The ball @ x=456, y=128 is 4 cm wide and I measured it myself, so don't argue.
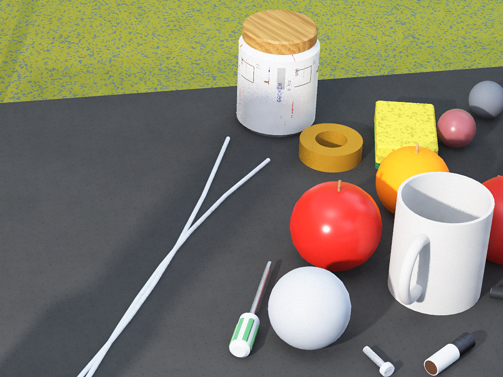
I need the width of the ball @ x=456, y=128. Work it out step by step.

Physical size = 4.0 cm (from the question)
No estimate is needed, so the answer is 4.0 cm.
